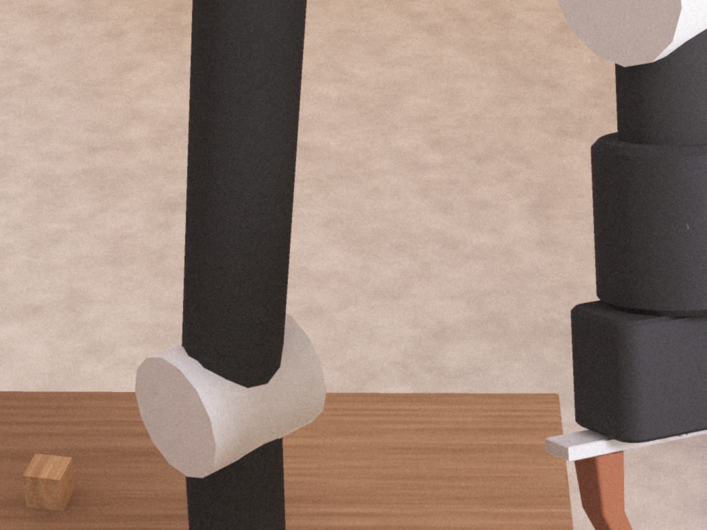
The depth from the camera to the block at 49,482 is 1251 mm.
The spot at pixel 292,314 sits 2954 mm from the camera.
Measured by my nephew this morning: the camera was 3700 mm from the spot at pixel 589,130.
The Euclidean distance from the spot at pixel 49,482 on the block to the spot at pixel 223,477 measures 220 mm.
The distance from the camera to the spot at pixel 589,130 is 3700 mm.
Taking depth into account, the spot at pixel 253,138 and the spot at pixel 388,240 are 2338 mm apart.
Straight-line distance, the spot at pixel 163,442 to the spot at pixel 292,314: 2022 mm.
